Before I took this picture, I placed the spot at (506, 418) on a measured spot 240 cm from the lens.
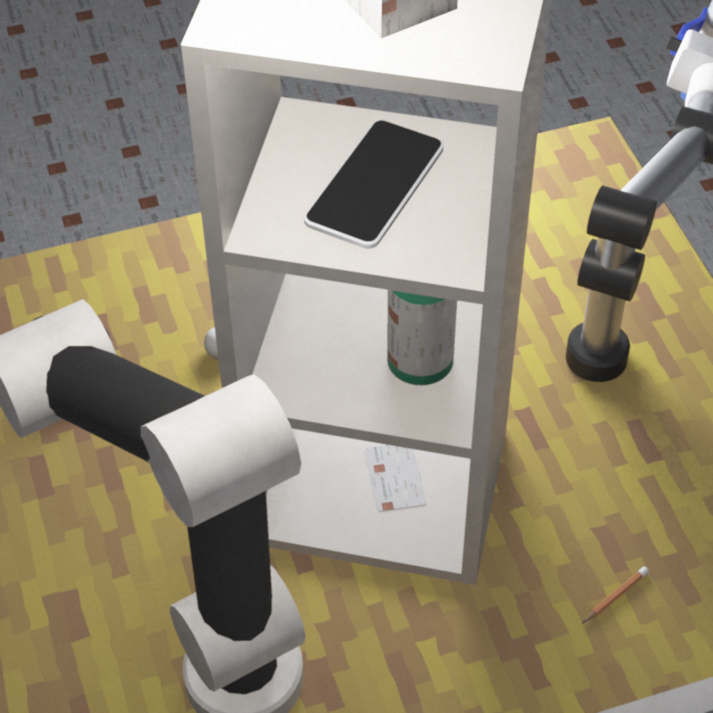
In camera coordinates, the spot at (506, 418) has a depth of 240 cm.
